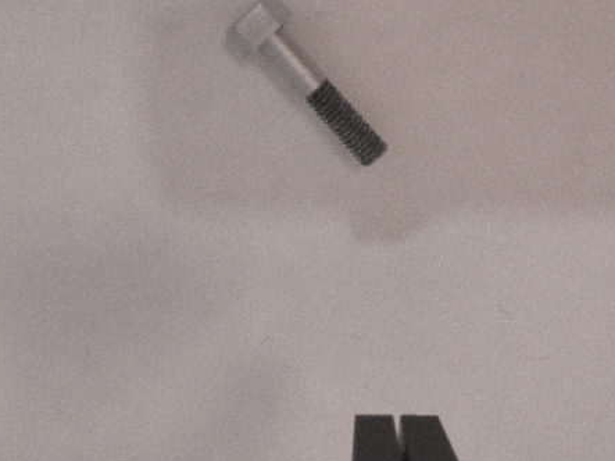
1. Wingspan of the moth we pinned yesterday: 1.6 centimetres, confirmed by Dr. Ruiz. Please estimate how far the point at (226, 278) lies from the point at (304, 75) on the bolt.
around 7.2 centimetres
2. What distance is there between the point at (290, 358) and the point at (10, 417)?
around 9.8 centimetres
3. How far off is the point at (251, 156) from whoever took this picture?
around 19.4 centimetres
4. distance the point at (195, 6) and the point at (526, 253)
around 12.7 centimetres
